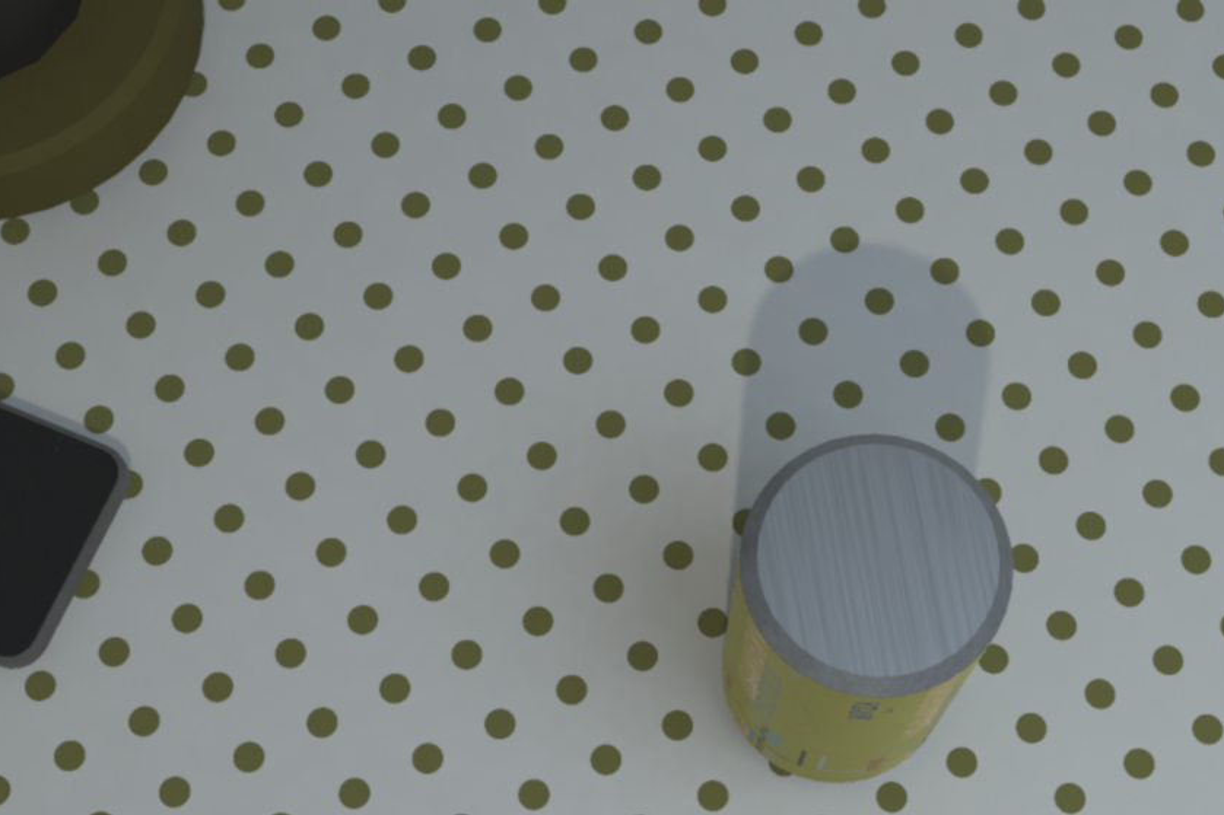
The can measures 2.5 inches across.
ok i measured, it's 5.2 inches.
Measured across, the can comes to 5.2 inches.
